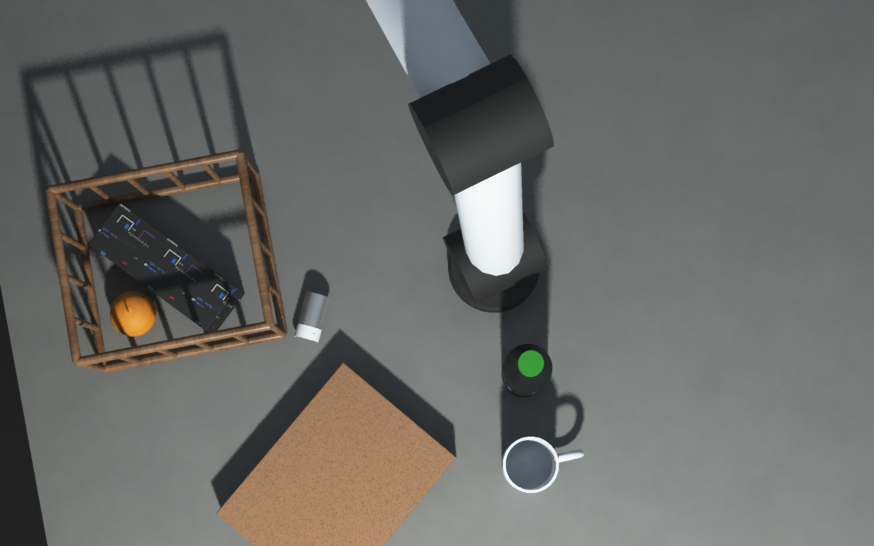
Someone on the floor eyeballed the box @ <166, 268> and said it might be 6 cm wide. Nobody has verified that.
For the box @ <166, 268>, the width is 7 cm.
